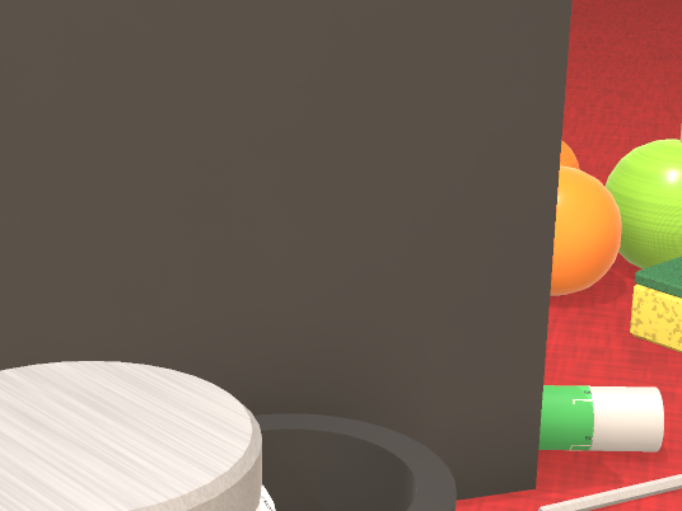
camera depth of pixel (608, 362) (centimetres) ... 66.2
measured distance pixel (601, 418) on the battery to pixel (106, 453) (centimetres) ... 32.6
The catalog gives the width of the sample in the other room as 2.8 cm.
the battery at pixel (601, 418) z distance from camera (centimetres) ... 55.9
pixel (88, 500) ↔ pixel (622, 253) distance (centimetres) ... 56.3
